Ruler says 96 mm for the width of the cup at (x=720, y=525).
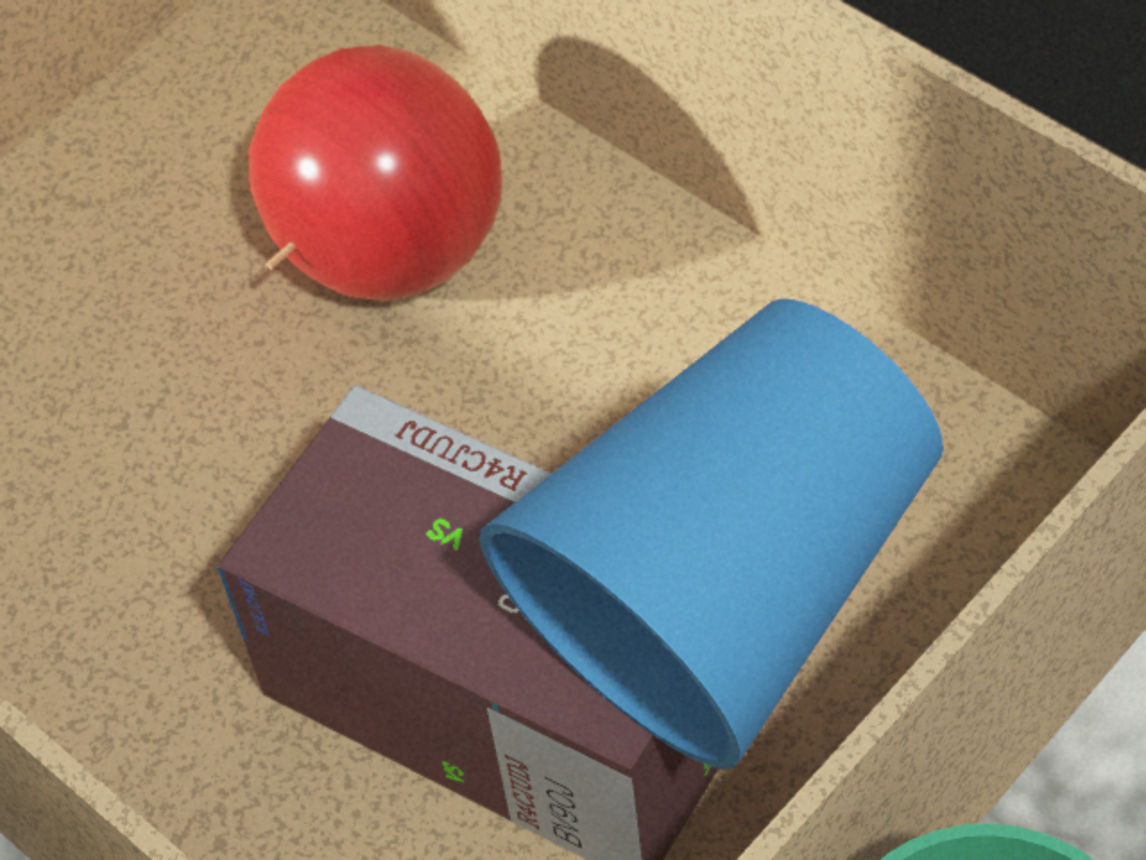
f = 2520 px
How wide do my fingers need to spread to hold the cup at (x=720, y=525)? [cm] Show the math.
Physical span ≈ 9.6 cm (as stated)
So the width is 9.6 cm.
